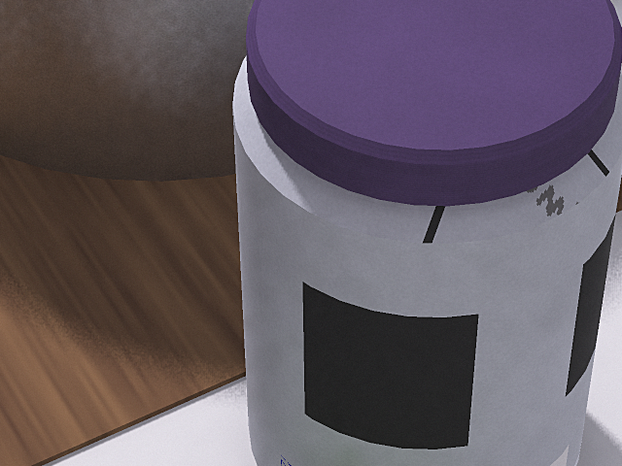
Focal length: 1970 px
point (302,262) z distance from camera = 39.8 centimeters
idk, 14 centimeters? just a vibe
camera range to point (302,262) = 39.8 centimeters
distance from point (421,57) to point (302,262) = 4.8 centimeters
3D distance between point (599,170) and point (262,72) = 6.9 centimeters
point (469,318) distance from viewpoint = 39.6 centimeters
